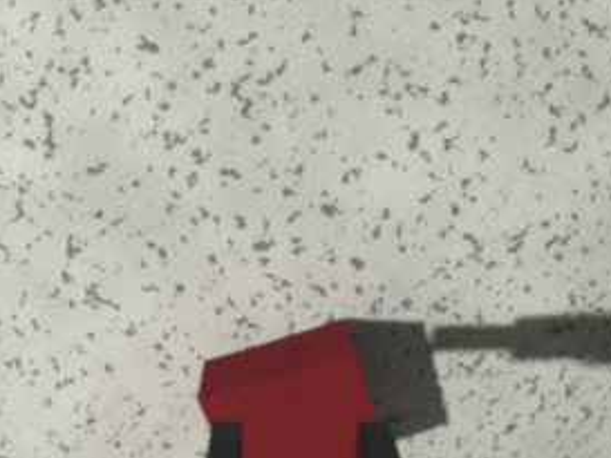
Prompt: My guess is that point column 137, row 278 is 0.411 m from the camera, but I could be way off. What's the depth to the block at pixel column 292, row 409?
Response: 0.222 m

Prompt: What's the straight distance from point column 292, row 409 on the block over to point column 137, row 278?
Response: 0.083 m

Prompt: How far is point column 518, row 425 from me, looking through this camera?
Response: 0.273 m

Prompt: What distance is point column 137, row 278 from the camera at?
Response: 0.238 m

